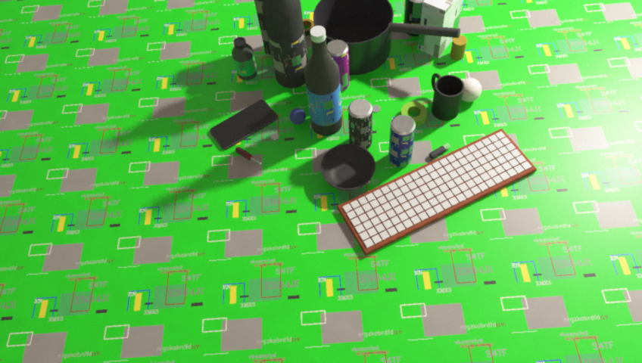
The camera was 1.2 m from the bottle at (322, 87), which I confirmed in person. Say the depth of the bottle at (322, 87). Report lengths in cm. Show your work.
Distance from the camera = 120.0 cm, as given
No estimate is needed, so the answer is 120.0 cm.
